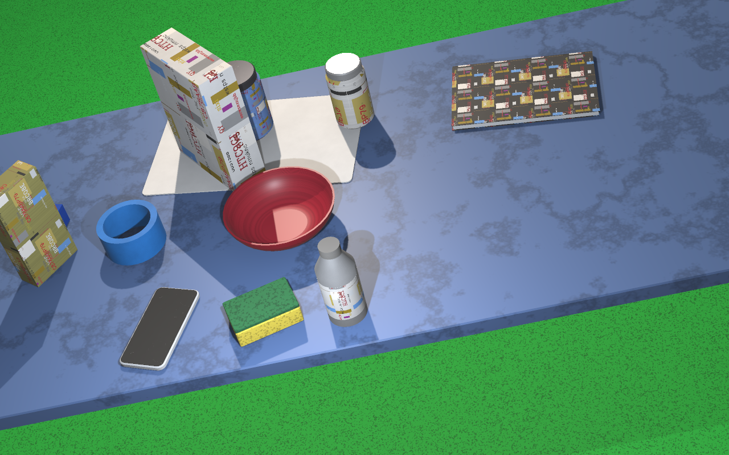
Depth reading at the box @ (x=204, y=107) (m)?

approximately 1.73 metres

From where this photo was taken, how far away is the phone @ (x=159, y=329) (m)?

approximately 1.65 metres

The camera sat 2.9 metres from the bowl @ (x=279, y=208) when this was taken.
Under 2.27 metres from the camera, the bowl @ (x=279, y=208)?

no

